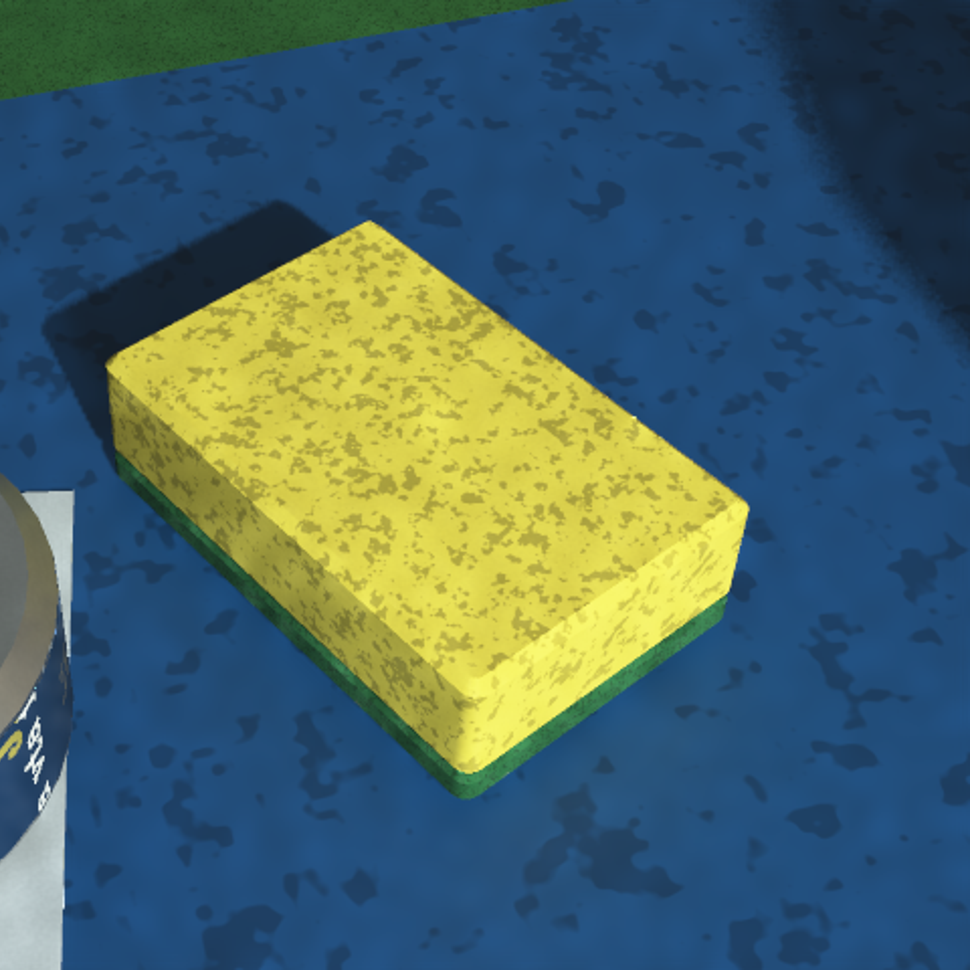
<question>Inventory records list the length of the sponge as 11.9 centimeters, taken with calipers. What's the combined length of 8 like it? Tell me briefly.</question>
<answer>That comes to 95.2 centimeters.</answer>
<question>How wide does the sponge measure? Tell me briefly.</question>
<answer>Edge to edge, the sponge spans 8 centimeters.</answer>
